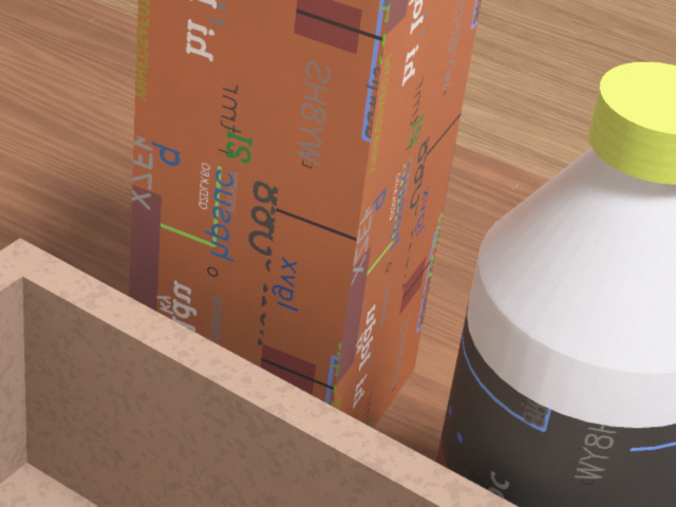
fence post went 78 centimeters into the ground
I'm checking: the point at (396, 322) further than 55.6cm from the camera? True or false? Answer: False
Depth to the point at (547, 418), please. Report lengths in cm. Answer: 36.6cm
